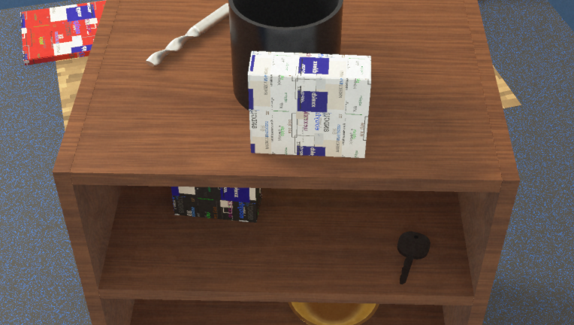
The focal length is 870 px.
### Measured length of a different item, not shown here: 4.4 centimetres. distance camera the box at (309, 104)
59.3 centimetres.

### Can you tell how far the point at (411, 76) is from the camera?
69.3 centimetres.

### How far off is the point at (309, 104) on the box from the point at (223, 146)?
7.9 centimetres.

